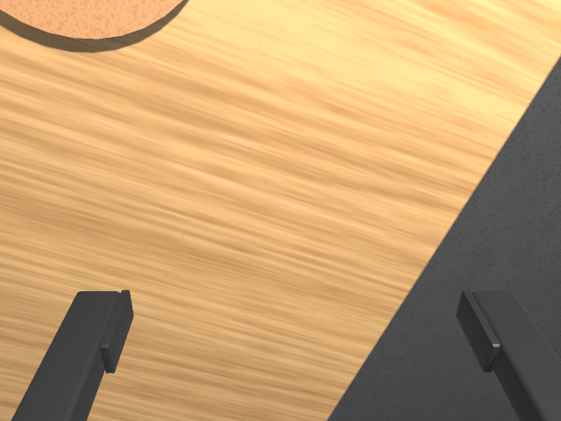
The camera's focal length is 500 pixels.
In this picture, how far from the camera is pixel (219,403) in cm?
28.8
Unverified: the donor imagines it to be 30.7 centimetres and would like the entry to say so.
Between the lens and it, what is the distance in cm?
28.8
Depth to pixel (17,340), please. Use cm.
25.9
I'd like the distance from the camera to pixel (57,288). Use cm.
24.3
